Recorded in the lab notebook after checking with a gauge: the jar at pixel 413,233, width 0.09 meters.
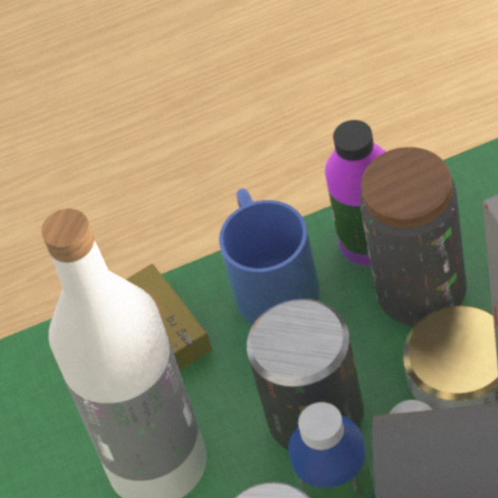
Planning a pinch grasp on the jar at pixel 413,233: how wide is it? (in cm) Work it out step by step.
Actual span ≈ 9.0 cm (as stated)
Answer: 9.0 cm
